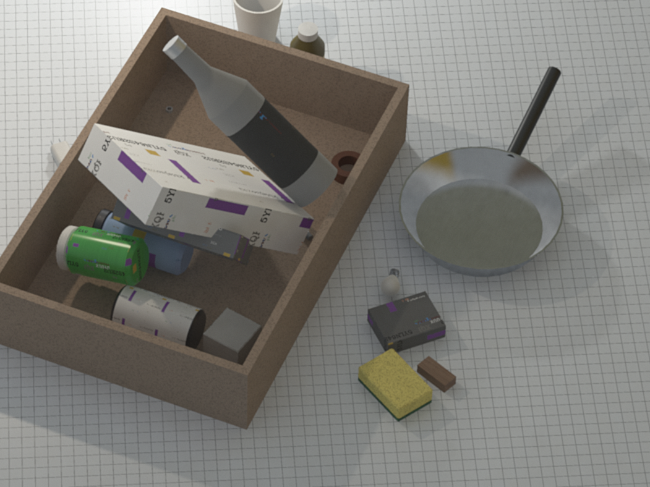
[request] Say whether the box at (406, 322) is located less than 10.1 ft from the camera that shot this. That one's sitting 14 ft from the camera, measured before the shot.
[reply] Nope
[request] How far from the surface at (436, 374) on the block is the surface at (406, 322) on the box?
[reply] ~0.3 ft
